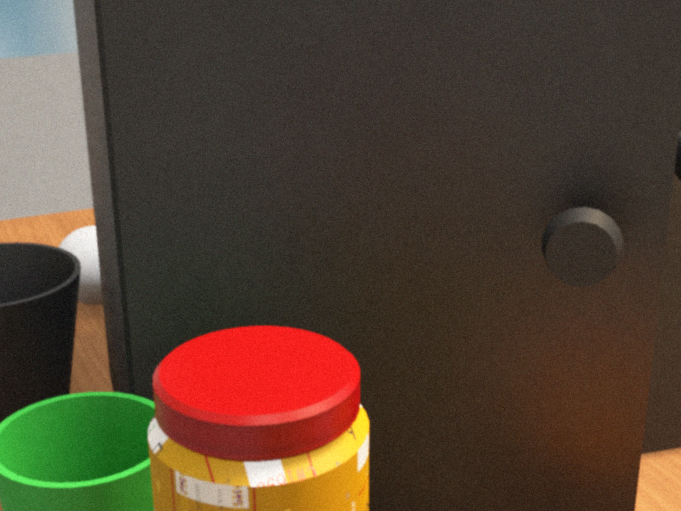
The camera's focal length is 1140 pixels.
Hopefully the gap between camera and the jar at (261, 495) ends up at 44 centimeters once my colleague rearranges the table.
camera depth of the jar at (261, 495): 32 centimeters.
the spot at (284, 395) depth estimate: 33 centimeters.
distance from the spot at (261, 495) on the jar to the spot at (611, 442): 18 centimeters.
